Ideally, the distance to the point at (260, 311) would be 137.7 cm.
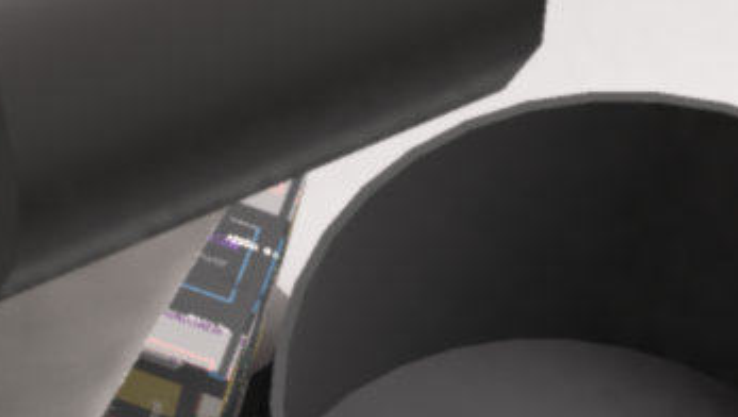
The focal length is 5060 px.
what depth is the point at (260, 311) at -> 118.9 cm.
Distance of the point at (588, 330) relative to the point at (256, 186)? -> 64.9 cm.
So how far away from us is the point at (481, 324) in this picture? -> 135.6 cm.
